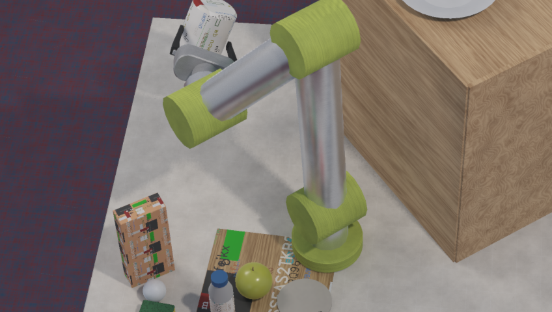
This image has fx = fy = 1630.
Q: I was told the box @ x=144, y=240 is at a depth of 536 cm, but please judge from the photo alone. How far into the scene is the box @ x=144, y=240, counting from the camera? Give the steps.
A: Real span ≈ 9.3 cm
Edges: (119, 244), (169, 235)
Span in pixels = sqrt((169 - 119)^2 + (244 - 235)^2) = 51 px
Distance from the camera = focal length * real span / span in pixels = 1630 * 9.3 / 51 = 297.2 cm
